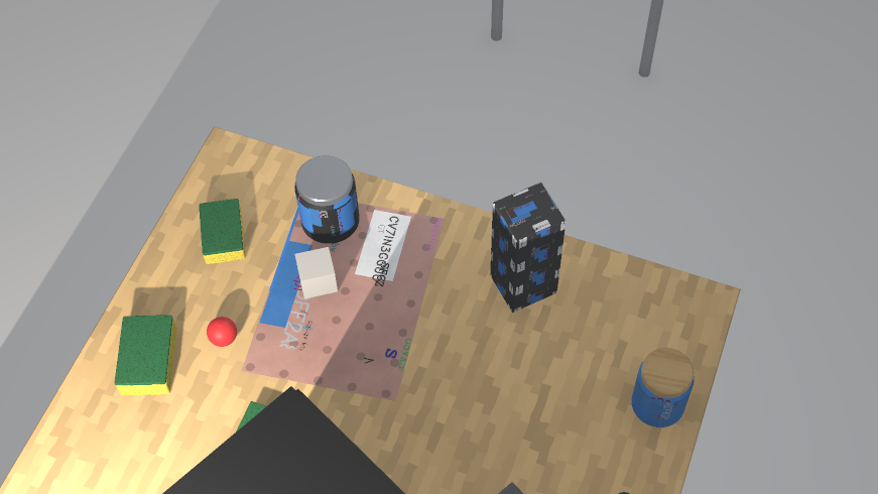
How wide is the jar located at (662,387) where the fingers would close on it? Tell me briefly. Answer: Width-wise, the jar located at (662,387) comes in at 0.07 m.
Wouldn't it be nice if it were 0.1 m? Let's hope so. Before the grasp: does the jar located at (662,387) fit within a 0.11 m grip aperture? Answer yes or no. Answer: yes
